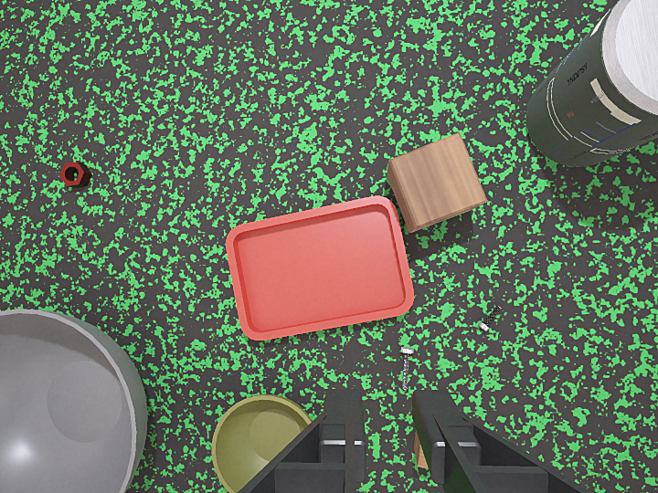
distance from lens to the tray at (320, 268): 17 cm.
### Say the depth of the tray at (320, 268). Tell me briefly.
Depth: 17 cm.

